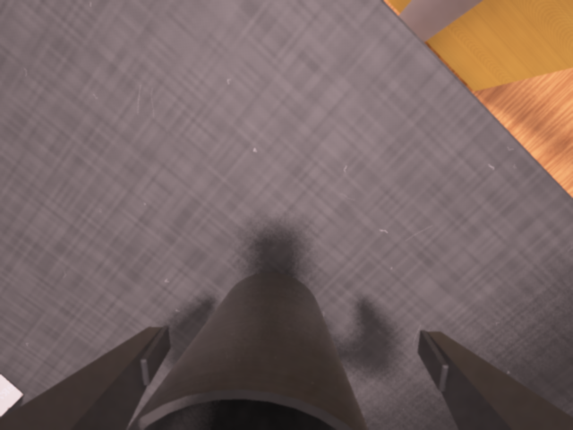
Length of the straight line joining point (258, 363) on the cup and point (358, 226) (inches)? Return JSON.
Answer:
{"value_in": 4.1}
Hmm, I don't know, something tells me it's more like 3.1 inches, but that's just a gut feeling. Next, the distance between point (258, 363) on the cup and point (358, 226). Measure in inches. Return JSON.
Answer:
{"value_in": 4.1}
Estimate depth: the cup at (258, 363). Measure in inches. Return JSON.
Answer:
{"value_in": 3.8}
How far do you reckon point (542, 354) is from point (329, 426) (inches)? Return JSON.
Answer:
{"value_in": 5.9}
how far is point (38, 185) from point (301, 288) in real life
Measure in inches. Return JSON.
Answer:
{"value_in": 6.2}
